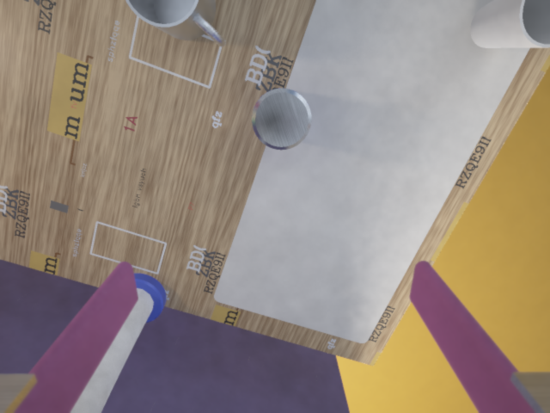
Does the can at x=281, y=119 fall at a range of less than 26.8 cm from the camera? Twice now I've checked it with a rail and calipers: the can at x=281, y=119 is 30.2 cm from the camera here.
no

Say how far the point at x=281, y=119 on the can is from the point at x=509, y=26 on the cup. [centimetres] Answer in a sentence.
The straight-line distance between the point at x=281, y=119 on the can and the point at x=509, y=26 on the cup is 22.7 cm.

